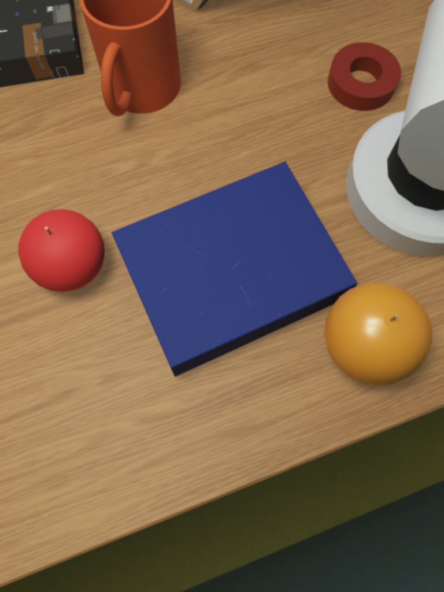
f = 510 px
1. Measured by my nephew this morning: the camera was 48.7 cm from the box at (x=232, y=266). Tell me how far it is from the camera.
It's 48.7 cm away.
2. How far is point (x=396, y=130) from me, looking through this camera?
54.1 cm from the camera.
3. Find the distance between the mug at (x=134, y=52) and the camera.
Depth: 51.3 cm.
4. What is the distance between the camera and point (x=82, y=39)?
The camera is 63.5 cm from point (x=82, y=39).
